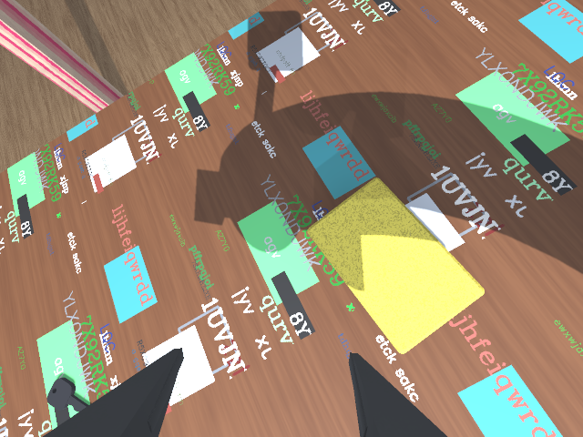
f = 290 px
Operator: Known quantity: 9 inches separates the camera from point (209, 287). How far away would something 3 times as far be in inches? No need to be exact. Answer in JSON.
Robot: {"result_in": 27}
